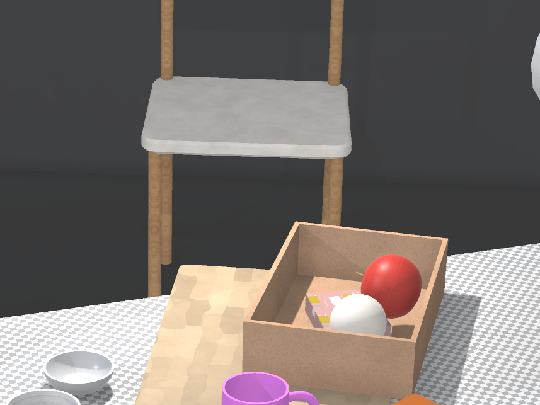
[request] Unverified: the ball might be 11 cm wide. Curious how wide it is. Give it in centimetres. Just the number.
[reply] 6
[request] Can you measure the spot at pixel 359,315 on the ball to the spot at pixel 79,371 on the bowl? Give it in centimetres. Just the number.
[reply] 33
